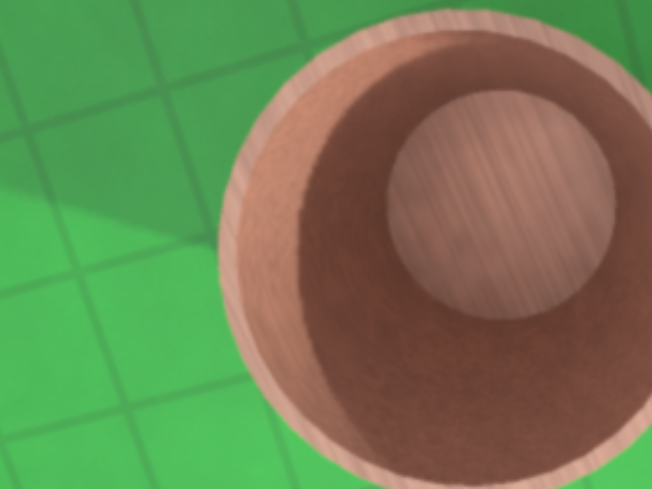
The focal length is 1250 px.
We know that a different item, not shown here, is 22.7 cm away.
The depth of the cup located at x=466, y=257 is 28 cm.
